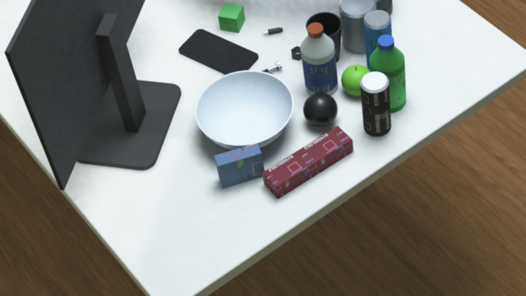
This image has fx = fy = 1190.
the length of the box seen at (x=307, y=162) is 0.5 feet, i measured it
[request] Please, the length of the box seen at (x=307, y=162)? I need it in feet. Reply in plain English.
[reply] 0.5 feet.
